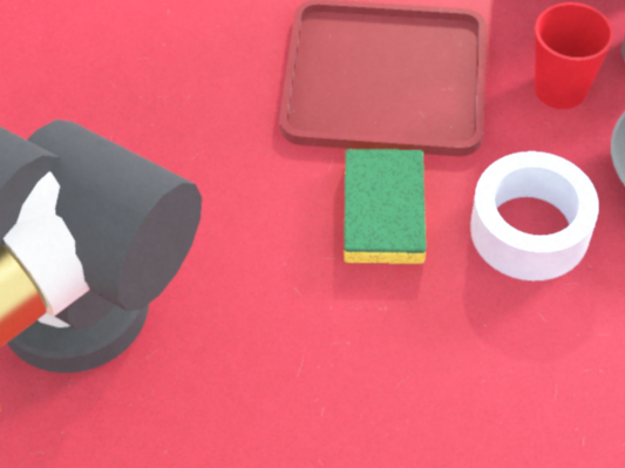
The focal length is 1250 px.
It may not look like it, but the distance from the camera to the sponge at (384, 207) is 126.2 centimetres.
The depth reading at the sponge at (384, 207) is 126.2 centimetres.
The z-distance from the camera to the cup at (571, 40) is 135.6 centimetres.
